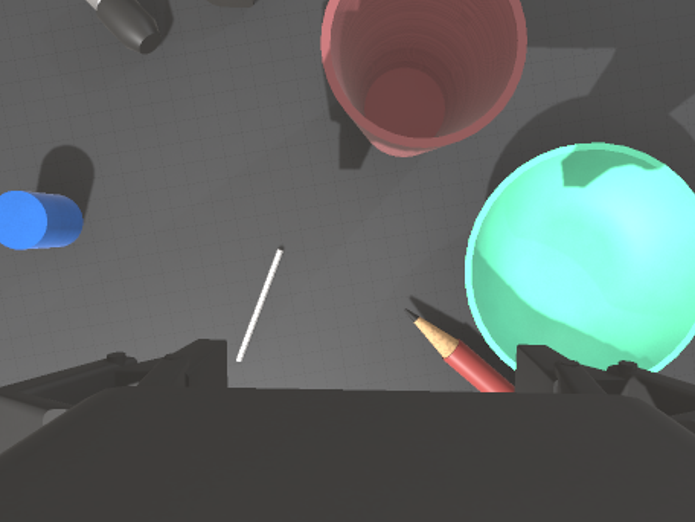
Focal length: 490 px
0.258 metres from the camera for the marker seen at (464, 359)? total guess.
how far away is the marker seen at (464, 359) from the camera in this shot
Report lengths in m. 0.241 metres
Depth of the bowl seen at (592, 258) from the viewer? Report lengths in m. 0.243 metres
